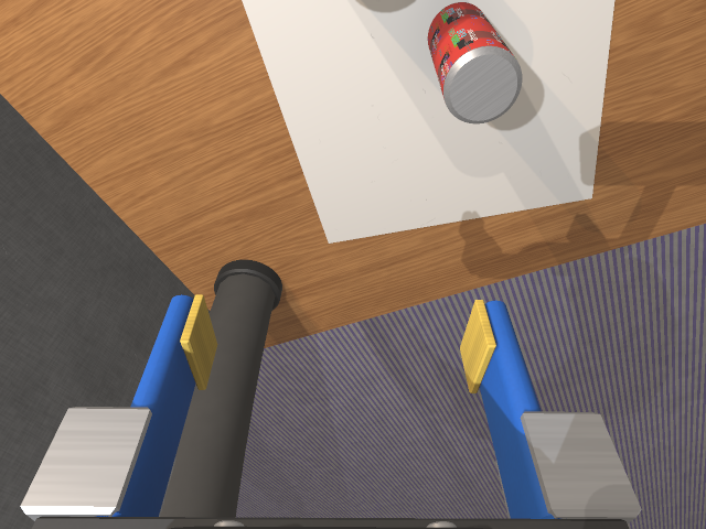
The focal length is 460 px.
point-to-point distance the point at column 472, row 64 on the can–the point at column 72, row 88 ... 15.6 inches
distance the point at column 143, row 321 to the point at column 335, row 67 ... 17.4 inches
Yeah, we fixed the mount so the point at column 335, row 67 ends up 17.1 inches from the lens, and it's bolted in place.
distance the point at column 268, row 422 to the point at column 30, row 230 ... 74.5 inches
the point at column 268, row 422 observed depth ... 88 inches
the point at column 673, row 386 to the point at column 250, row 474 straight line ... 85.7 inches
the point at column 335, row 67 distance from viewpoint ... 17.1 inches
